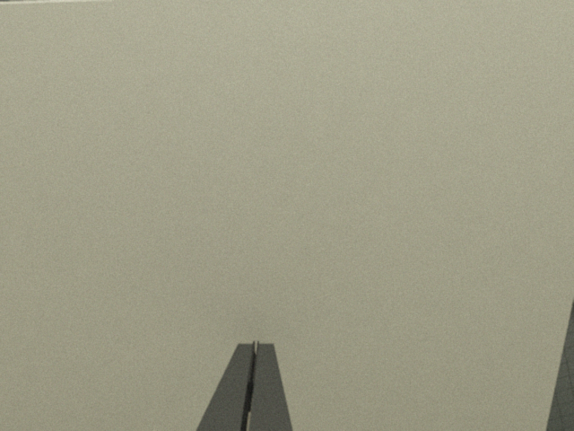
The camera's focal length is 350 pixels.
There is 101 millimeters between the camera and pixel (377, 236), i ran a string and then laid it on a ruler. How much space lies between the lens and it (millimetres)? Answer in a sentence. The camera is 101 millimeters from pixel (377, 236).
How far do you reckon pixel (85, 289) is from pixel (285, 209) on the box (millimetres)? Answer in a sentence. I get 66 millimeters.
